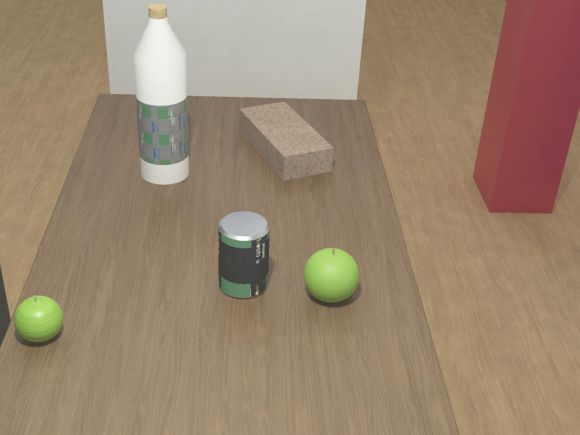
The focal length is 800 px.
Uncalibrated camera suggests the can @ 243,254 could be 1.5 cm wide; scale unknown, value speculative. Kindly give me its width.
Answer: 7.2 cm
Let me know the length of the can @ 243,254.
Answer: It's 12.6 cm long.
